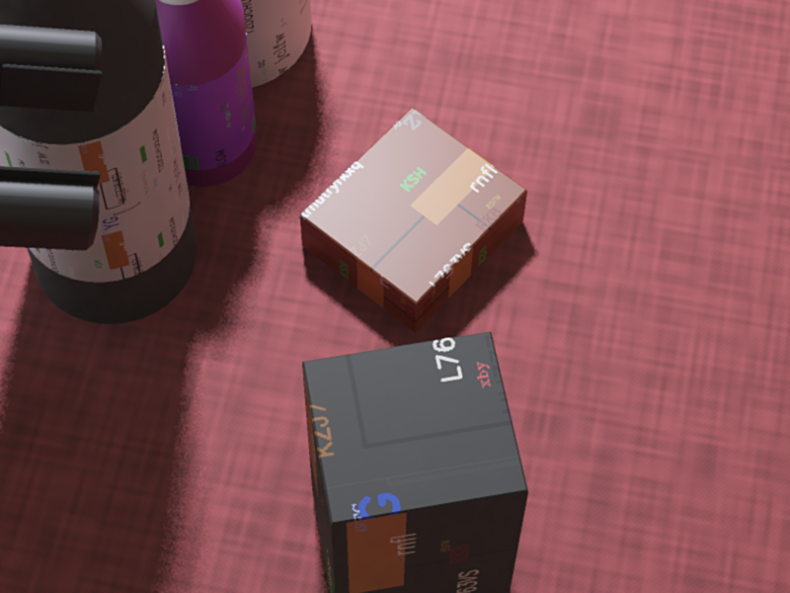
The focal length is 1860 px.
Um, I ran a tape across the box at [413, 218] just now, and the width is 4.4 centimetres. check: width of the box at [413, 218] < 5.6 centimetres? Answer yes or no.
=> yes
